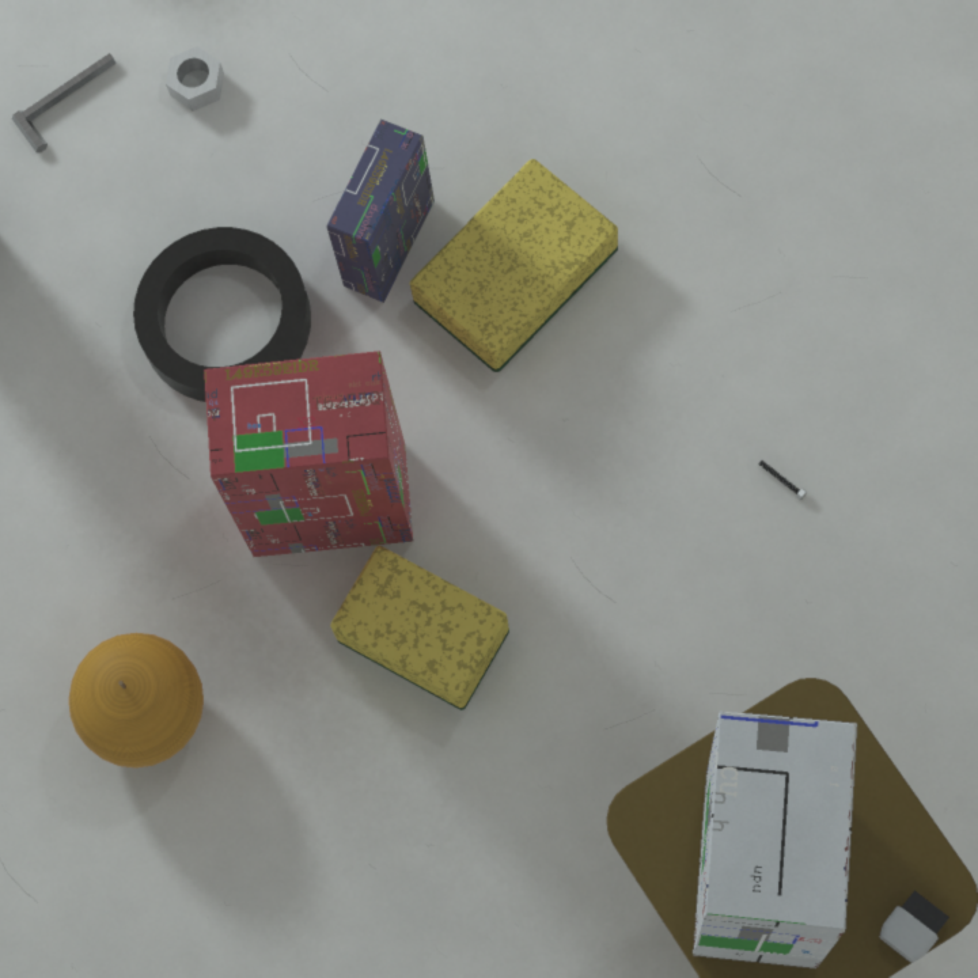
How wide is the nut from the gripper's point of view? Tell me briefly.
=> Looks like 4cm.
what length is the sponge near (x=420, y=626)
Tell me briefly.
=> Around 9cm, longest side.
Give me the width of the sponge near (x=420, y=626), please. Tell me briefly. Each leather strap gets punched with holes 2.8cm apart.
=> Roughly 6cm.
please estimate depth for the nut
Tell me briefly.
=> Looks like 154cm.
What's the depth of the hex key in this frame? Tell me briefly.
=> Somewhere near 154cm.
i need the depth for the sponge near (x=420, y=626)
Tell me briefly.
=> 138cm.
